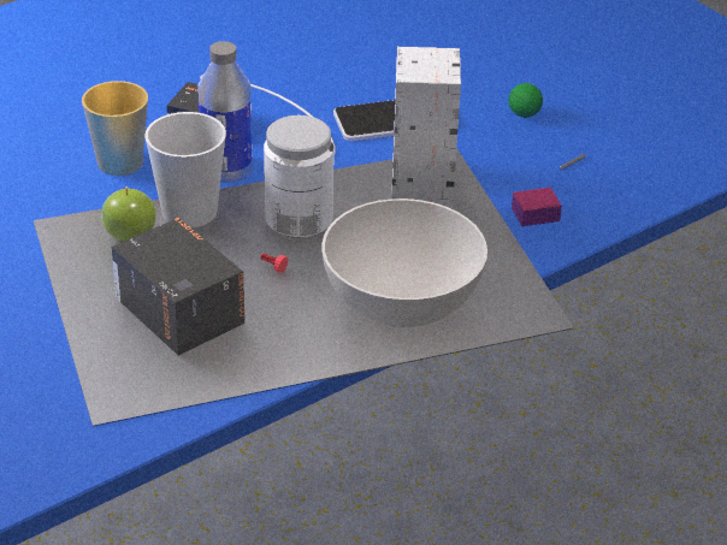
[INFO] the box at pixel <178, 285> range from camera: 172 cm.
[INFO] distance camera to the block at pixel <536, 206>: 192 cm.
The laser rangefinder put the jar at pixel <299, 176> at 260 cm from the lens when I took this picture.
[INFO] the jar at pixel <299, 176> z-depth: 260 cm.
